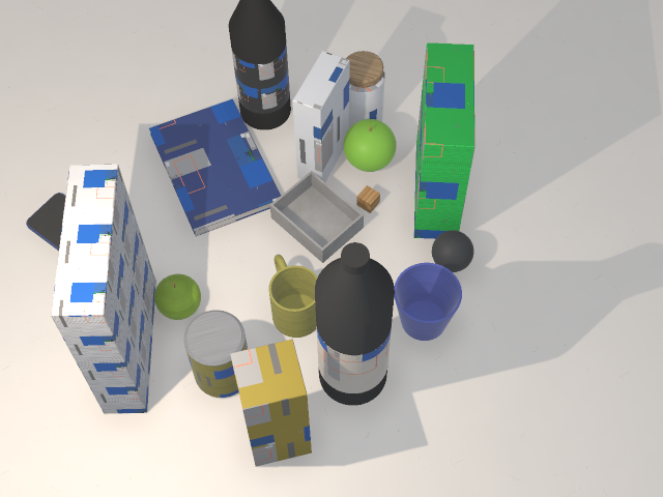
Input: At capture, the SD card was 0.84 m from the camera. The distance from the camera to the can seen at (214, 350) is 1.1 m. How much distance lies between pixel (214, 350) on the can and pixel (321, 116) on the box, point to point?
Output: 0.29 m.
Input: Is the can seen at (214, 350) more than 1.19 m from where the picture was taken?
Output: No.
